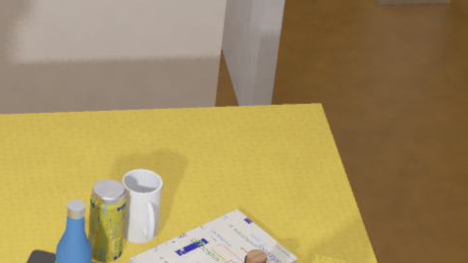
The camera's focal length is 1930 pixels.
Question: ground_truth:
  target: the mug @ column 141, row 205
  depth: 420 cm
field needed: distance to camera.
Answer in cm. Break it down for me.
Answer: Distance from the camera = 420.0 cm, as given
There's nothing to calculate: the depth is 420.0 cm.
